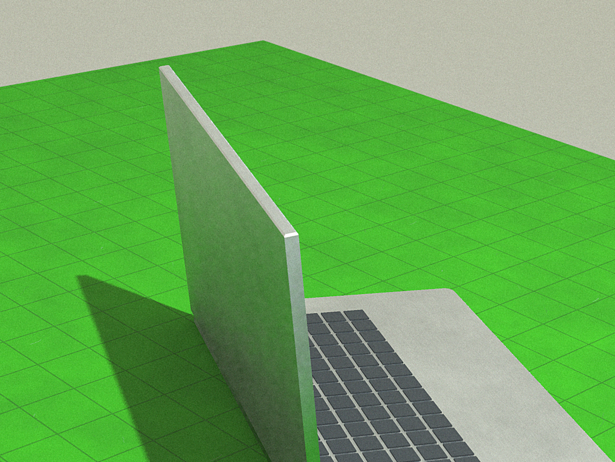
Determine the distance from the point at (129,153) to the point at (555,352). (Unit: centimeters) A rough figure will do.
56 centimeters
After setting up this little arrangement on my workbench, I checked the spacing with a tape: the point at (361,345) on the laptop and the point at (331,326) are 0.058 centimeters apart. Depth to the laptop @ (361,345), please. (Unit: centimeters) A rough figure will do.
111 centimeters
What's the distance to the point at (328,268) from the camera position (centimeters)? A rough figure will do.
127 centimeters
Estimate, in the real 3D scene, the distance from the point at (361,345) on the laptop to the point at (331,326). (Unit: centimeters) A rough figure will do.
About 4 centimeters, going by the photo. Is 0.058 centimeters a typo?
